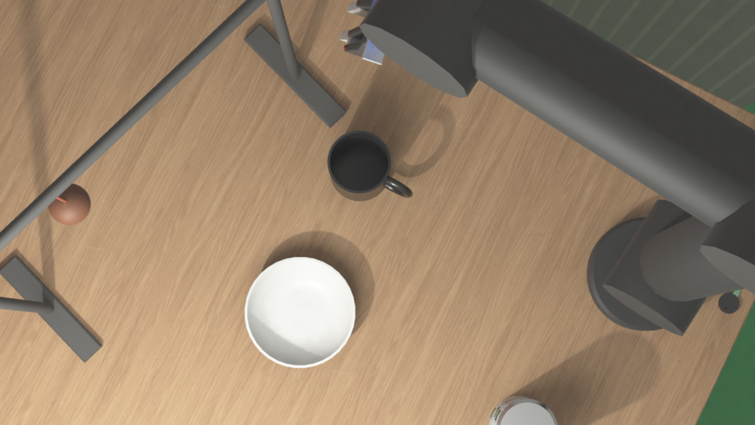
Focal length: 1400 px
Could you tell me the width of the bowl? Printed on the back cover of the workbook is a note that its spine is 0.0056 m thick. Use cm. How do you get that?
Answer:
Depth ≈ 175.4 cm
Opposite edges: (245, 312), (355, 312)
Size in pixels = 355 - 245 = 110 px
True size = depth × size in pixels / focal length = 175.4 × 110 / 1400 = 13.8 cm
